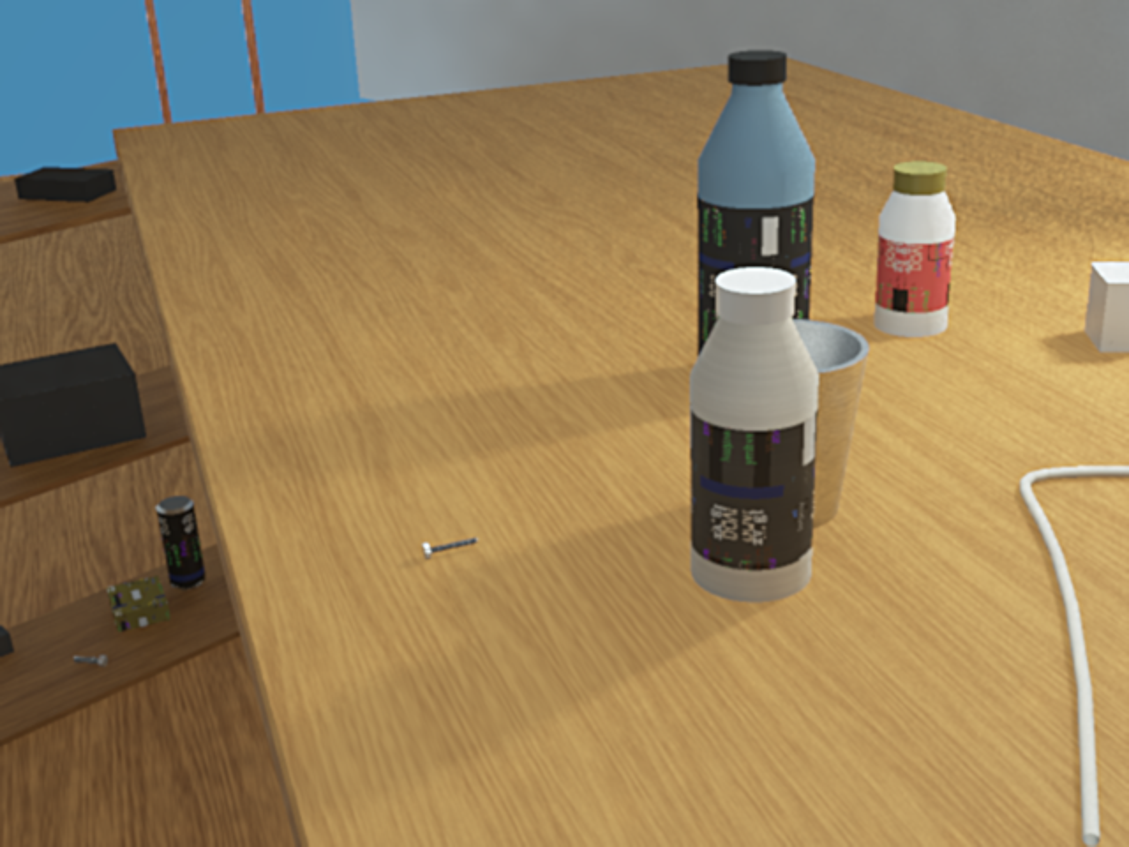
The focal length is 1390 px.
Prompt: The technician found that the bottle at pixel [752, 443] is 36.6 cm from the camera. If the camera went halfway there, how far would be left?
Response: That would be 18.3 cm.

